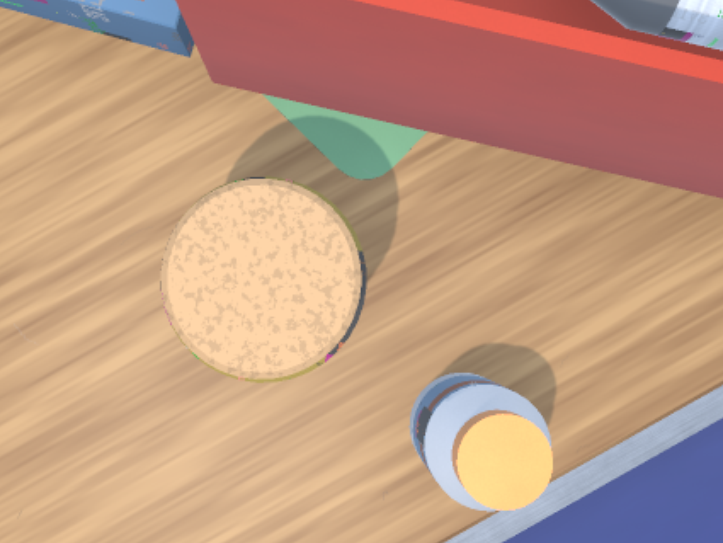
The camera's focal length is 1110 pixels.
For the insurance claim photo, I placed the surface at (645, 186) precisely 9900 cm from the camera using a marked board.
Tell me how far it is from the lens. It looks closer to 45.4 cm, so I'd double-check that 9900 cm.
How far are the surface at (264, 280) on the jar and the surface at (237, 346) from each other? Roughly 2 cm
